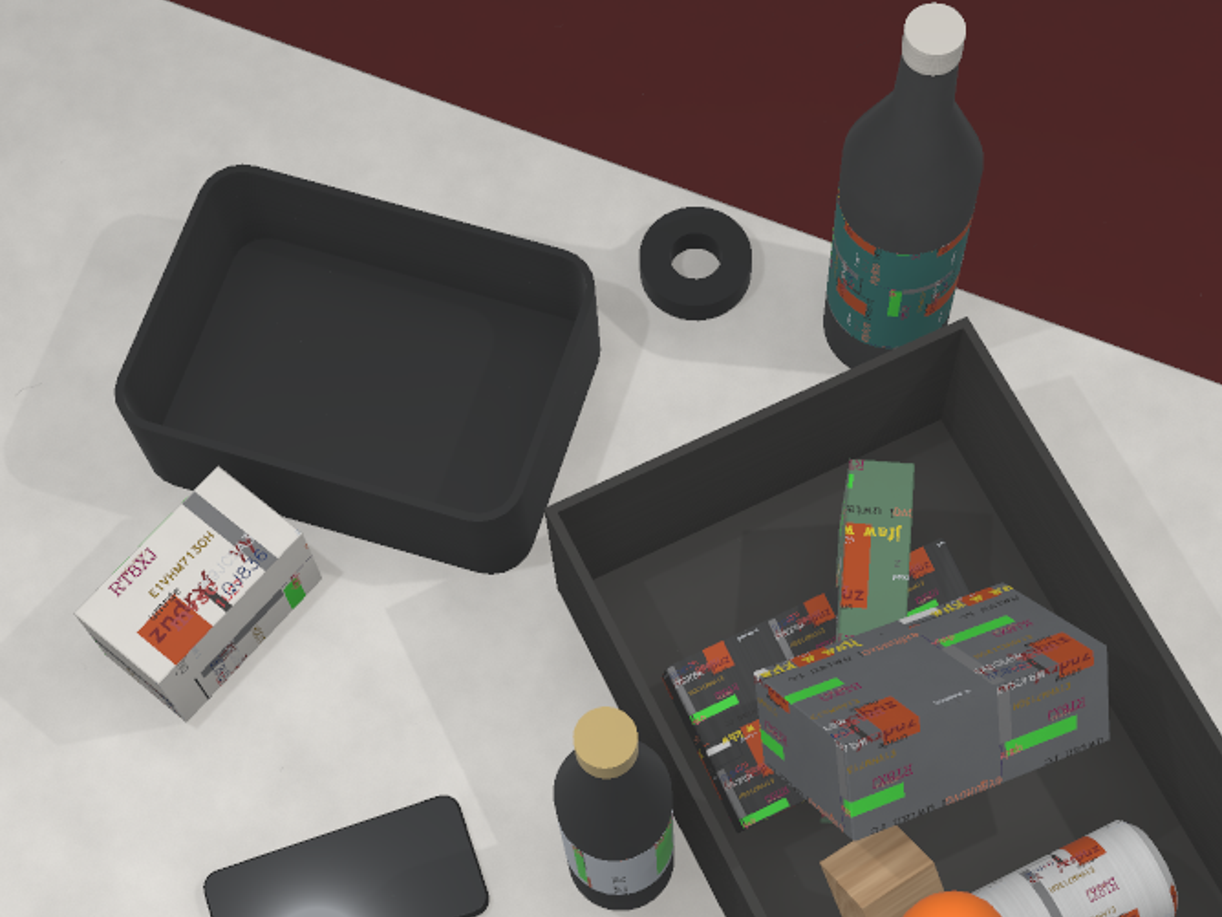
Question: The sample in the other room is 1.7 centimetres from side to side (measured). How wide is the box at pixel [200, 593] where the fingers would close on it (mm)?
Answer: 120

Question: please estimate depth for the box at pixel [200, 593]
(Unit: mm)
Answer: 1198

